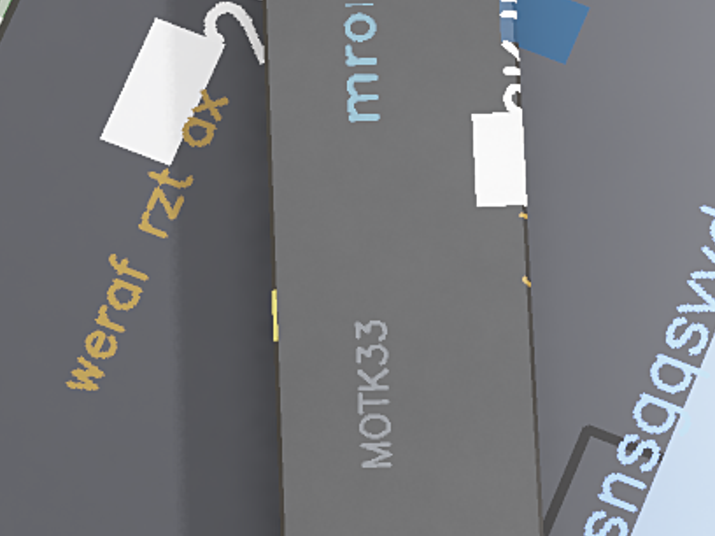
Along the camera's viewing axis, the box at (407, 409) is 928 mm out.
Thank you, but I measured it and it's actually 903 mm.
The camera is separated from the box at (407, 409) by 903 mm.
